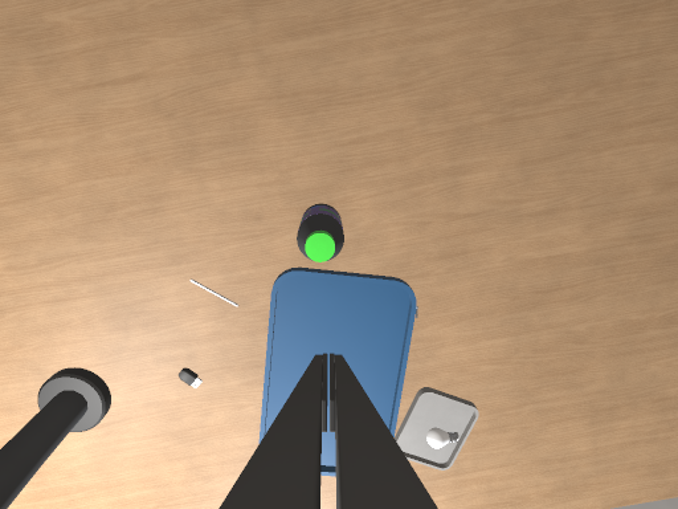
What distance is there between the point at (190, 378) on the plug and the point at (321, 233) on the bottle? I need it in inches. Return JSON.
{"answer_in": 12.3}
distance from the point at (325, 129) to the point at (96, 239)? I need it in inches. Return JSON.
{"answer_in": 12.6}
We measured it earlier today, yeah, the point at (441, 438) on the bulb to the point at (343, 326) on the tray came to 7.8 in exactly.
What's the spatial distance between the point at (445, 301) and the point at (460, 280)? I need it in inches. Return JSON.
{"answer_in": 1.3}
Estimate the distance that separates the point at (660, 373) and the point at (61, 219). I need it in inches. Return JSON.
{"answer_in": 30.9}
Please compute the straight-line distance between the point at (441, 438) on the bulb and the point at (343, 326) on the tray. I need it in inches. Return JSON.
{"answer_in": 7.8}
